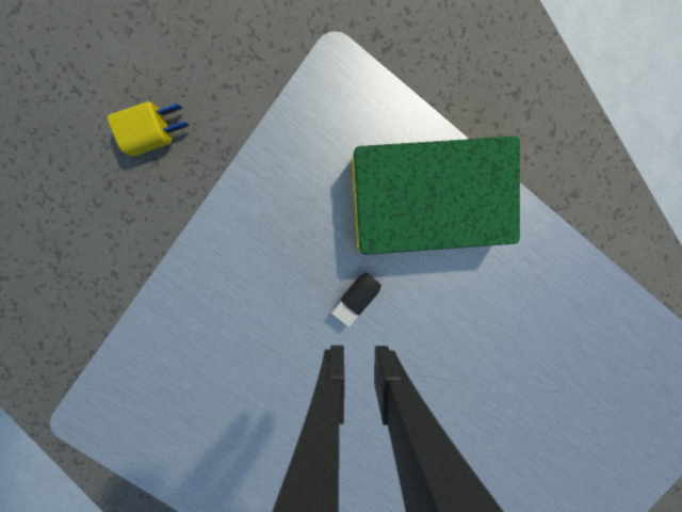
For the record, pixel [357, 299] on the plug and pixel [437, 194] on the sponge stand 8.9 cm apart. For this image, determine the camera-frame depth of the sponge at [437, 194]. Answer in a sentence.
Relative to the camera, the sponge at [437, 194] sits at a depth of 18.3 cm.
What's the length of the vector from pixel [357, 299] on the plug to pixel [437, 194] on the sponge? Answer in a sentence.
From pixel [357, 299] on the plug to pixel [437, 194] on the sponge it is 8.9 cm.
